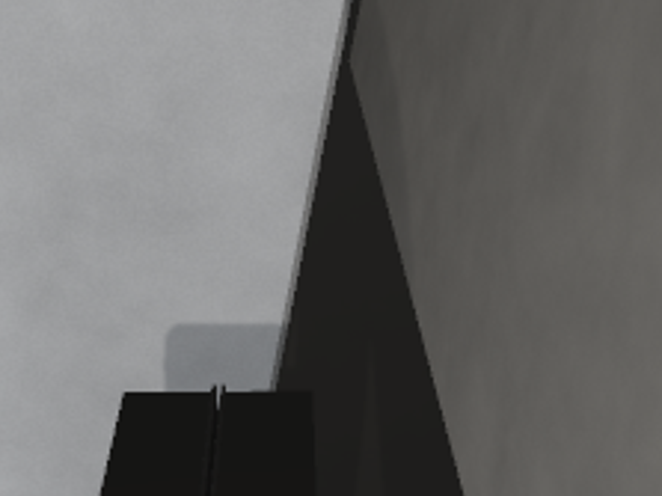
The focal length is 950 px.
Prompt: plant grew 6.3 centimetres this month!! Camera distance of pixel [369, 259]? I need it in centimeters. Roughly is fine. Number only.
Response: 132

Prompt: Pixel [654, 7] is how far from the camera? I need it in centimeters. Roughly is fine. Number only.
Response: 39

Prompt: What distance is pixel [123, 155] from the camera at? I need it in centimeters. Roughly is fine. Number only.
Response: 22

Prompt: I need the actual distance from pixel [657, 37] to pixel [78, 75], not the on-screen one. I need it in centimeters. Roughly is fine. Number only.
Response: 27

